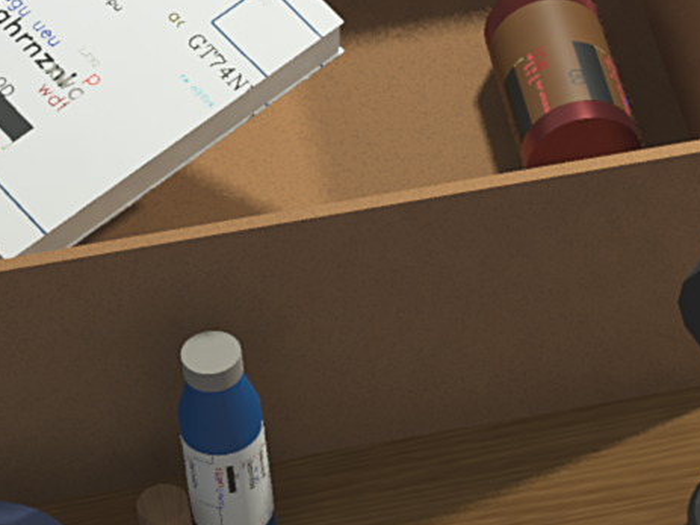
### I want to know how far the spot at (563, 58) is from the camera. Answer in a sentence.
The camera is separated from the spot at (563, 58) by 6.7 feet.

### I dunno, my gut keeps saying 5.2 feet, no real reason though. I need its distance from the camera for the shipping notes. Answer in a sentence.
The distance between the lens and the spot at (563, 58) is 6.7 feet.

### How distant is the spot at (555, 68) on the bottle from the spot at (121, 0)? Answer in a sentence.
Between the spot at (555, 68) on the bottle and the spot at (121, 0), the distance is 0.8 feet.

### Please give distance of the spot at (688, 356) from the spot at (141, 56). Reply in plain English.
Straight-line distance, the spot at (688, 356) to the spot at (141, 56): 1.1 feet.

